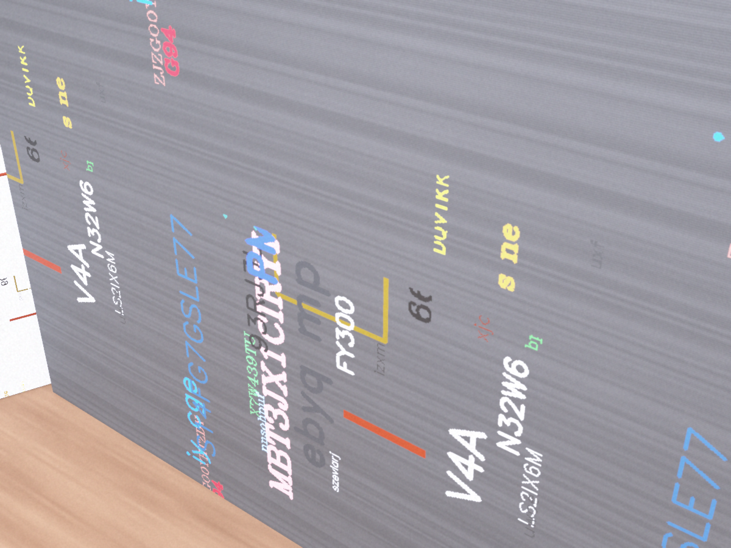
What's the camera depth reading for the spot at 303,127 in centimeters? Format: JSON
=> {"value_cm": 21.6}
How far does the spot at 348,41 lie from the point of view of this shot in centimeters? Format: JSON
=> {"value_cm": 19.7}
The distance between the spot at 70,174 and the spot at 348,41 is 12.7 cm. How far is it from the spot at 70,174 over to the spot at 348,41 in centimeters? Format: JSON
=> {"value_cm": 12.7}
